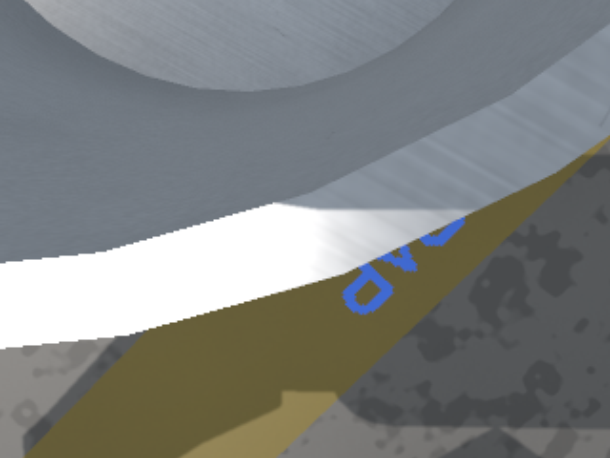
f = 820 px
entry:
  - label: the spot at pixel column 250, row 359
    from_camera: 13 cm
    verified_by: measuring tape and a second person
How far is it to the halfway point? Going by the figure you gave, it's 6.5 cm.
